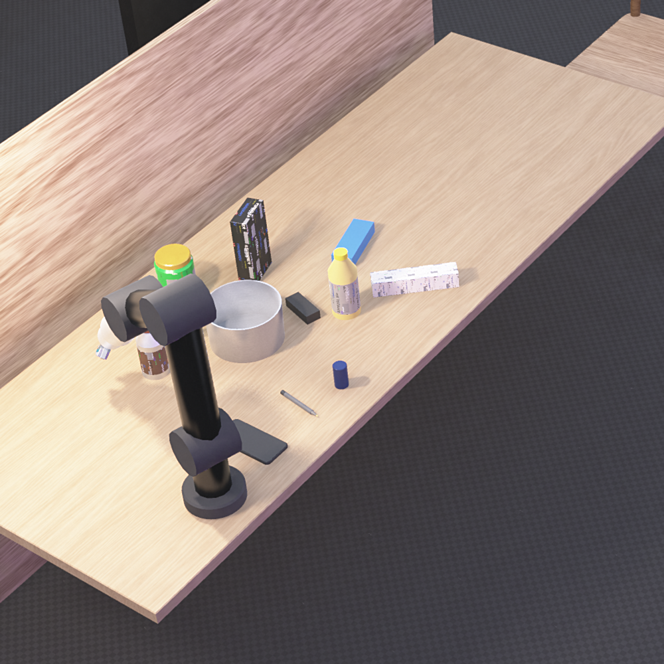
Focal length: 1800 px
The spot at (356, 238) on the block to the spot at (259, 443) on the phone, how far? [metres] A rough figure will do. 0.7 m.
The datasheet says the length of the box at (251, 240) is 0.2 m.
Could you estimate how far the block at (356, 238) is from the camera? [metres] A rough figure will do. 4.5 m.
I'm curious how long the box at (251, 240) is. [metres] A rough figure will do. 0.2 m.
